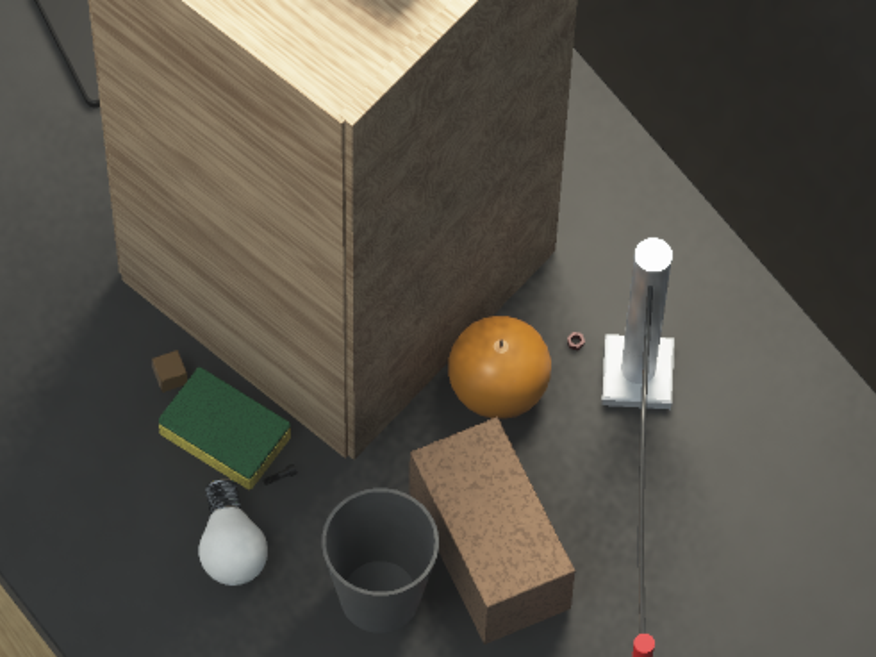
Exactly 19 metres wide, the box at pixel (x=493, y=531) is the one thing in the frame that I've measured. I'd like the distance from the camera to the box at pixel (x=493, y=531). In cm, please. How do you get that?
19 metres can't be right, so I'll go by the picture.
Physical size: about 8.8 cm
Endpoints: (442, 554), (541, 505)
Size in pixels = sqrt((541 - 442)^2 + (554 - 505)^2) = 110 px
Focal length: about 4390 px
Distance from the camera = focal length * physical size / size in pixels = 4390 * 8.8 / 110 = 351.2 cm
